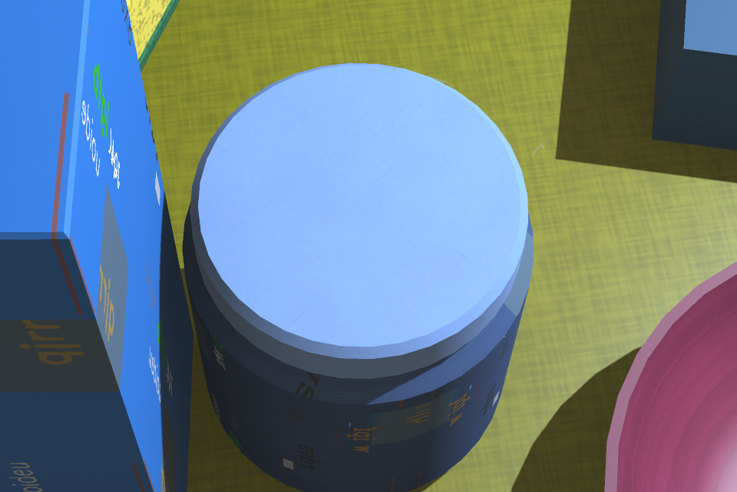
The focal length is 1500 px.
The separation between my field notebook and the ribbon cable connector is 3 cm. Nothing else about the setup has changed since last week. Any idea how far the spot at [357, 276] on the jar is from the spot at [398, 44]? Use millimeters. approximately 160 millimetres
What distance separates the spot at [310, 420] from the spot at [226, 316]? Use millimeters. approximately 33 millimetres
